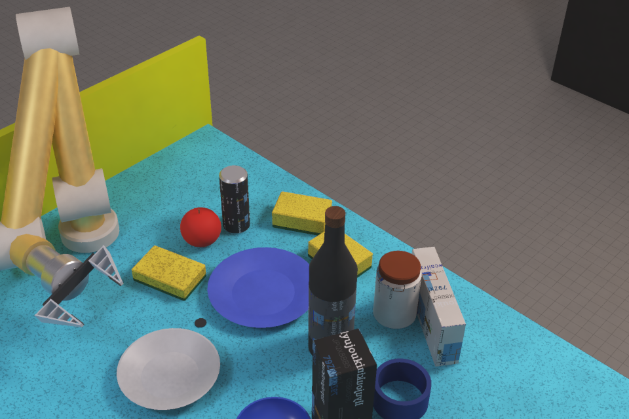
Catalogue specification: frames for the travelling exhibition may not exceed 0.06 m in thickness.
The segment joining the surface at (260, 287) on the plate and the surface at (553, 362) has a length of 0.52 m.
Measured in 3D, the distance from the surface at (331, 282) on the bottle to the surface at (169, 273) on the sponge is 0.37 m.
